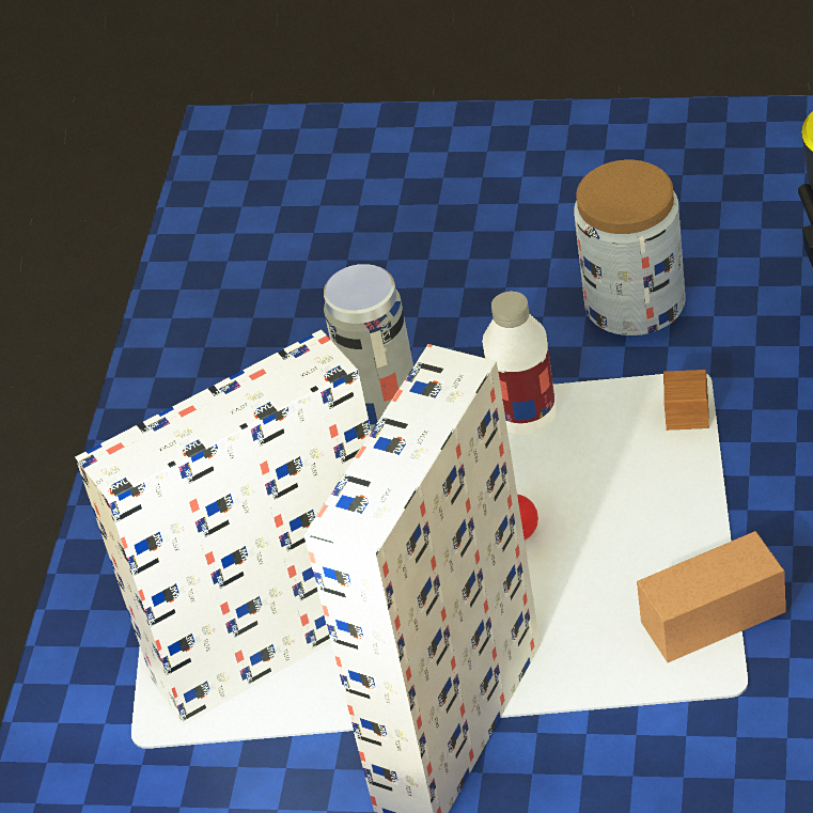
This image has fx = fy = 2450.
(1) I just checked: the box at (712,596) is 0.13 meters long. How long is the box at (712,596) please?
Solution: 0.13 meters
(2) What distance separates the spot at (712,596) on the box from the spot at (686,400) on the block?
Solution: 0.25 meters
